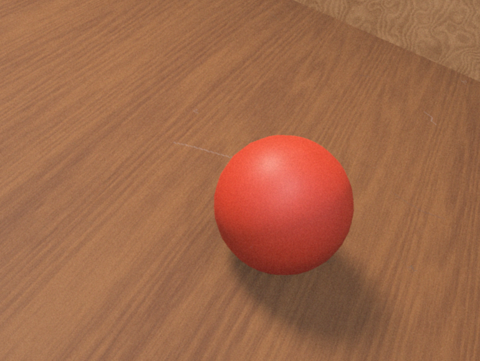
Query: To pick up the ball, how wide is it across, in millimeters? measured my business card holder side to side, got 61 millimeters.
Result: 41 millimeters.
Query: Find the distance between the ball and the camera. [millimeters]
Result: 176 millimeters.
